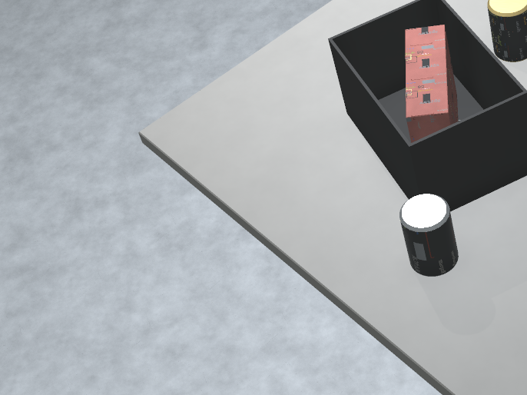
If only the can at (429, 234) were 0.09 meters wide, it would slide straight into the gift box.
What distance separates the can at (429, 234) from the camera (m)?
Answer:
The can at (429, 234) is at a depth of 1.95 meters.
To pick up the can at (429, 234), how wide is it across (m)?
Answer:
The width of the can at (429, 234) is 0.07 meters.
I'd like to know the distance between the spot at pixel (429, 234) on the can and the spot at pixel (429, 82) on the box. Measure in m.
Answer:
The direct distance between the spot at pixel (429, 234) on the can and the spot at pixel (429, 82) on the box works out to 0.26 meters.
